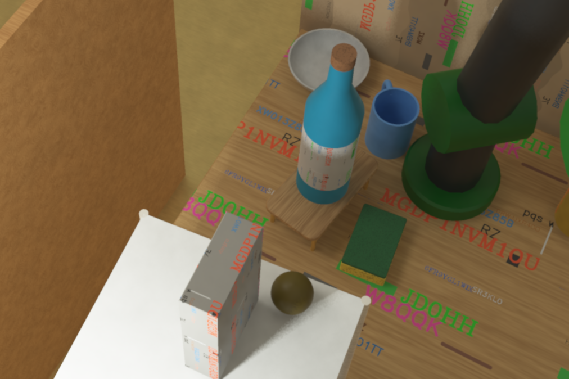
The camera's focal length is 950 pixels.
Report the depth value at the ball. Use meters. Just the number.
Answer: 0.974
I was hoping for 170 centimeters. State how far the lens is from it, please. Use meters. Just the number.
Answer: 0.974
